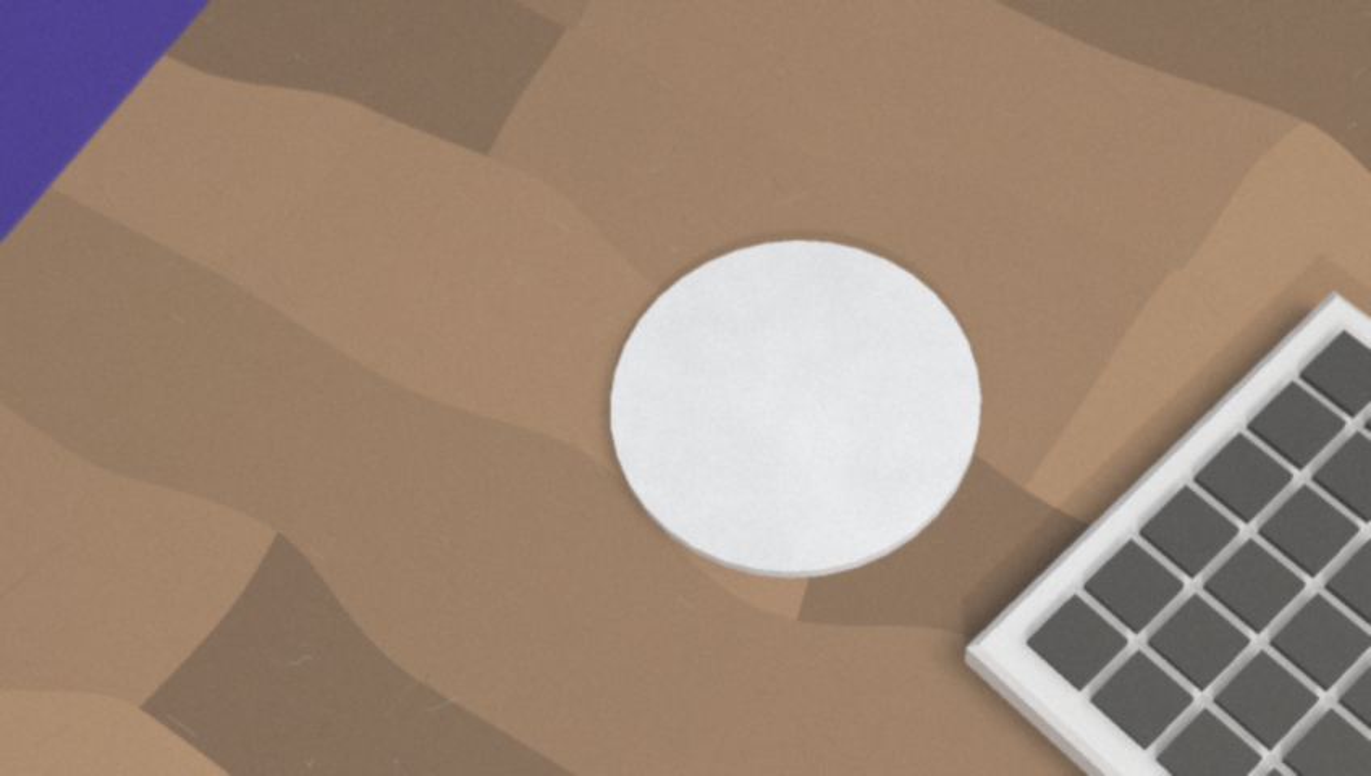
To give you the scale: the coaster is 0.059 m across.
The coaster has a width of 0.059 m.
